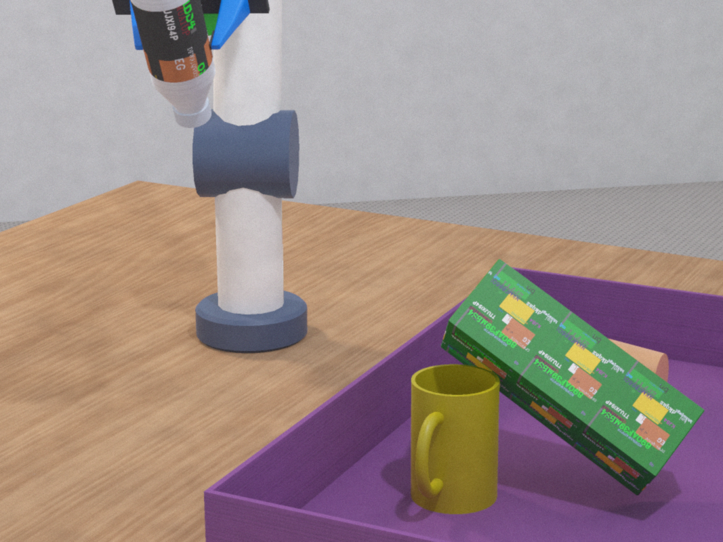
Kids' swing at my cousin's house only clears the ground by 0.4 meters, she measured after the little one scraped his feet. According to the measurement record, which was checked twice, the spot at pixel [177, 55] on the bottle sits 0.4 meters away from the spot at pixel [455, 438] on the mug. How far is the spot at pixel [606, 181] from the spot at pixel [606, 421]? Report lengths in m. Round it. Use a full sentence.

From the spot at pixel [606, 181] to the spot at pixel [606, 421] it is 4.2 meters.

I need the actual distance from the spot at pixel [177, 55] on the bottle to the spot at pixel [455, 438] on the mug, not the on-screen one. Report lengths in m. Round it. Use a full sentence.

The spot at pixel [177, 55] on the bottle and the spot at pixel [455, 438] on the mug are 0.4 meters apart.

